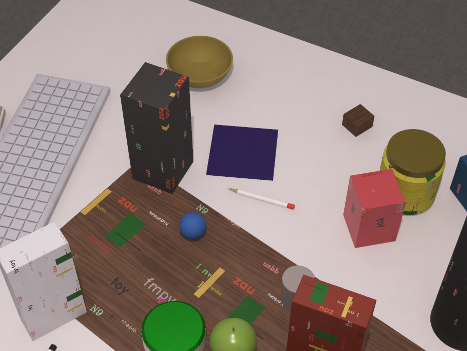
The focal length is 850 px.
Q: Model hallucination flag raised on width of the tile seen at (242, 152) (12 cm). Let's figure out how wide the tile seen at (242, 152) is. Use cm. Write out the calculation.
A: Depth ~ 134.6 cm
Endpoints: (210, 149), (275, 155)
Size in pixels = sqrt((275 - 210)**2 + (155 - 149)**2) = 65 px
Real size = depth * size in pixels / focal length = 134.6 * 65 / 850 = 10.3 cm
